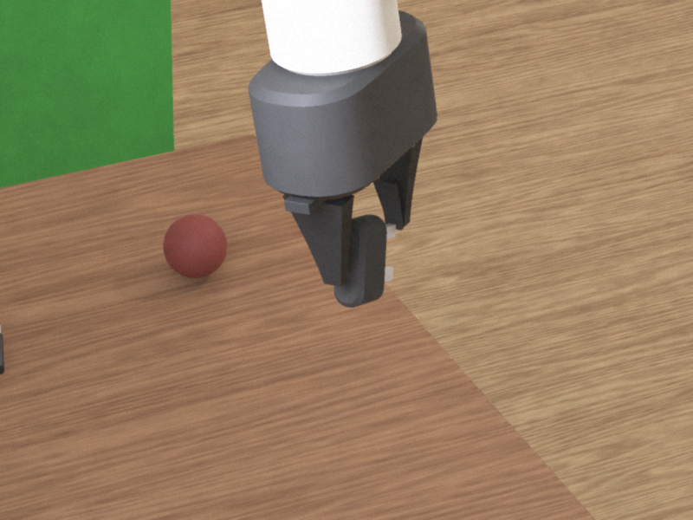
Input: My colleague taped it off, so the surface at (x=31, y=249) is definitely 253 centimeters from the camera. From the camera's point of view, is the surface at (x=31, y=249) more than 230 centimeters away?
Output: Yes.
